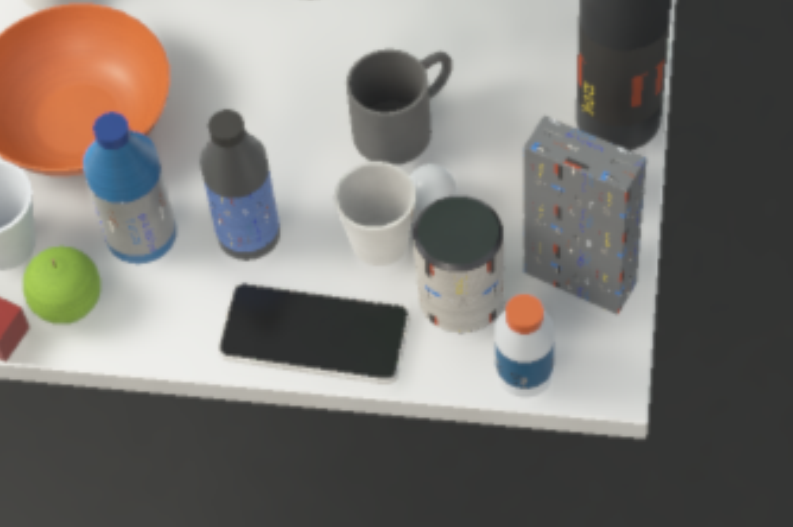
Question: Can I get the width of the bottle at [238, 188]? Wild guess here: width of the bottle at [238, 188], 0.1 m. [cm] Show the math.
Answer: Distance ≈ 179.3 cm
Opposite edges: (208, 191), (268, 178)
Span in pixels = √((268 − 208)² + (191 − 178)²) = 61 px
Focal length ≈ 2120 px
Physical span = distance × span in pixels / focal length = 179.3 × 61 / 2120 = 5.2 cm
